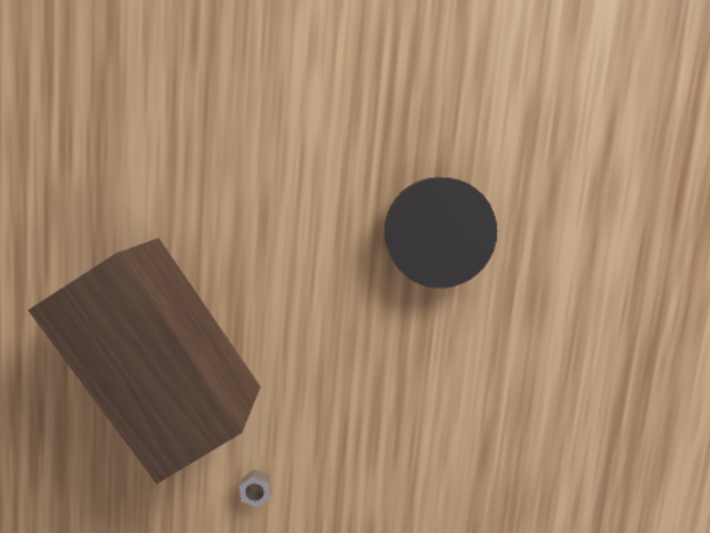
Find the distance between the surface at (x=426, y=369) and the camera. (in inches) 9.7 inches
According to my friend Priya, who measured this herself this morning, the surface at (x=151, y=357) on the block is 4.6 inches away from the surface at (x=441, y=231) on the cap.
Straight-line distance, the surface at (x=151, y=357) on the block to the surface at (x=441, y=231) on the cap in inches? 4.6 inches
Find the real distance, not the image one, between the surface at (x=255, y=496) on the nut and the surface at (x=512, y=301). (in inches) 5.5 inches
